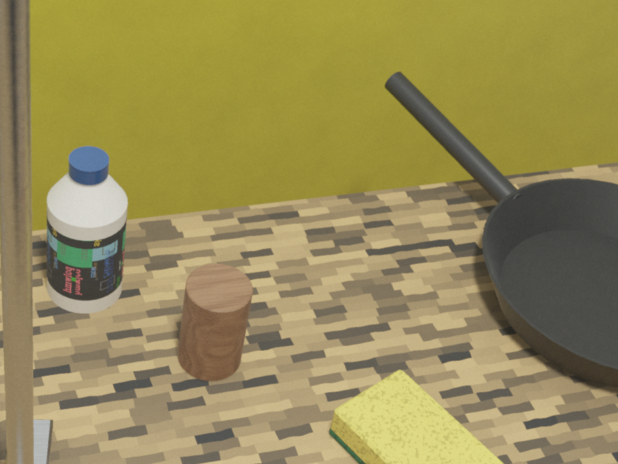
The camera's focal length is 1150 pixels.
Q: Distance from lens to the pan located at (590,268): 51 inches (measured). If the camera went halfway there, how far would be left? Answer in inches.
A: It works out to 25.5 inches.
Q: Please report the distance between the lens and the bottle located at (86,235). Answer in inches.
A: The depth is 41.8 inches.
